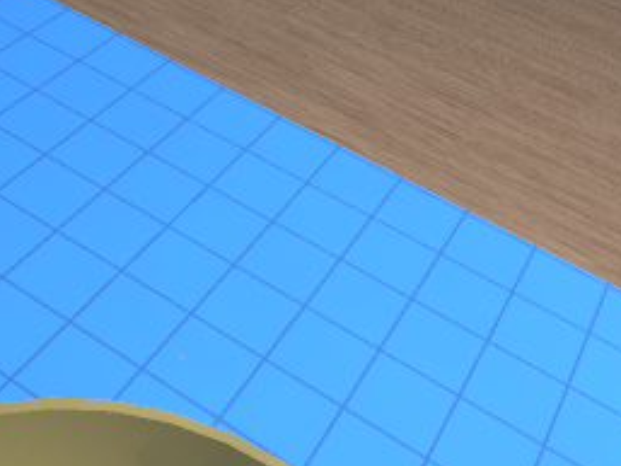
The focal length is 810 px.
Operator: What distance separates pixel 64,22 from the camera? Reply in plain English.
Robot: Pixel 64,22 sits 38.7 centimetres from the camera.
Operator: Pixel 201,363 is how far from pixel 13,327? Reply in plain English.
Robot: The Euclidean distance from pixel 13,327 to pixel 201,363 measures 6.5 centimetres.
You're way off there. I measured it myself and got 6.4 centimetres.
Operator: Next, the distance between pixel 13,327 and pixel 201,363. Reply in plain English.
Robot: The straight-line distance between pixel 13,327 and pixel 201,363 is 6.4 centimetres.
